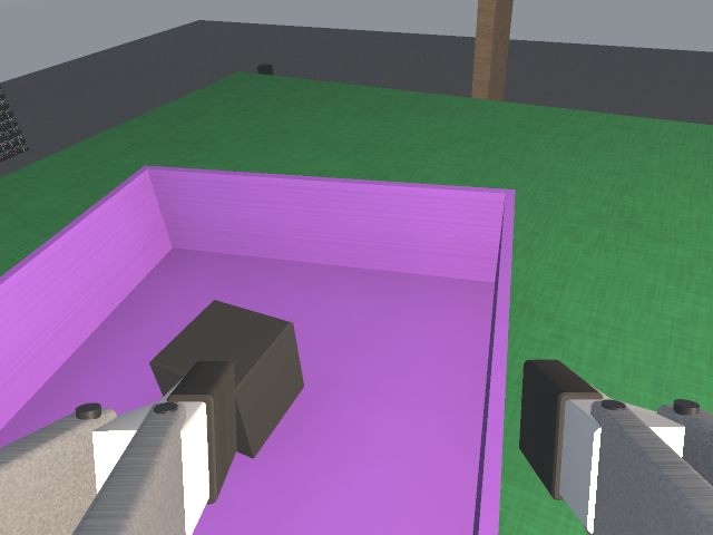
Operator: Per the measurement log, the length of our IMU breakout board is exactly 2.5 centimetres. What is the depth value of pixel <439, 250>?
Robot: 32 centimetres
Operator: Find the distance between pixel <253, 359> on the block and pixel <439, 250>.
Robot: 14.5 centimetres
